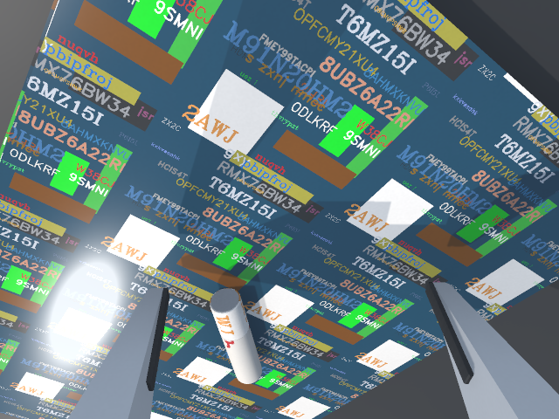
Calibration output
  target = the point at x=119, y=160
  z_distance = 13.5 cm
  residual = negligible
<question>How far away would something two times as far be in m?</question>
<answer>0.27</answer>
